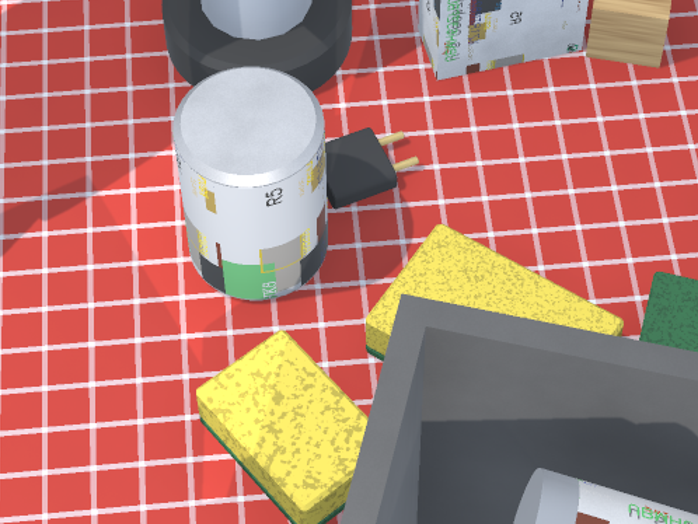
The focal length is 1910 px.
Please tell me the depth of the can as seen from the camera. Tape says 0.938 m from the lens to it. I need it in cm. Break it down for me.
Depth = 93.8 cm (given)
Answer: 93.8 cm
